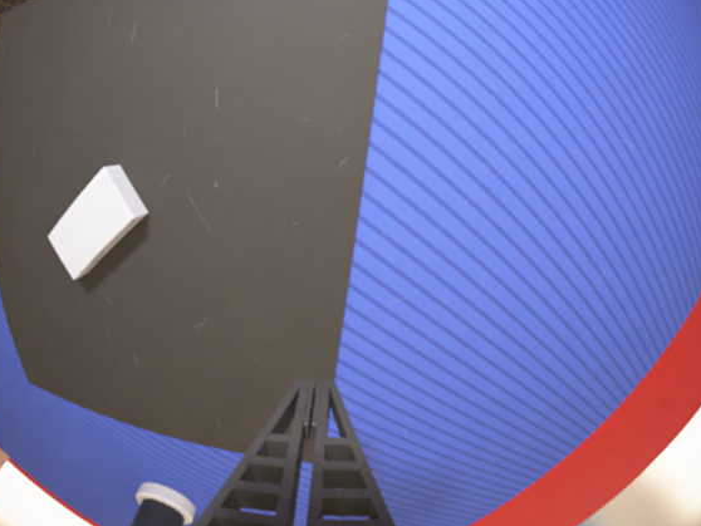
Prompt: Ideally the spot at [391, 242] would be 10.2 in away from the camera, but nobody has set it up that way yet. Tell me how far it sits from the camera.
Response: ~9.2 in

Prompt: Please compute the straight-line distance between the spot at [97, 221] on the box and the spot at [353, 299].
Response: ~8.1 in

